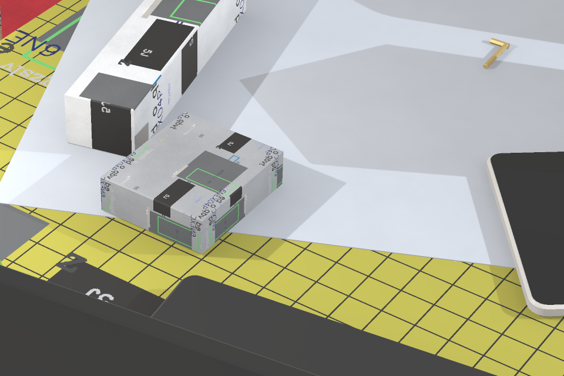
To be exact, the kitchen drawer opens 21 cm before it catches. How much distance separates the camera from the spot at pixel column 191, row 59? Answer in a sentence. The camera is separated from the spot at pixel column 191, row 59 by 115.9 cm.
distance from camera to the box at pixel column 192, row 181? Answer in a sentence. The distance from the camera to the box at pixel column 192, row 181 is 104.3 cm.
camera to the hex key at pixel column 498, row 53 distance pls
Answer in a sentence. The z-distance from the camera to the hex key at pixel column 498, row 53 is 120.6 cm.
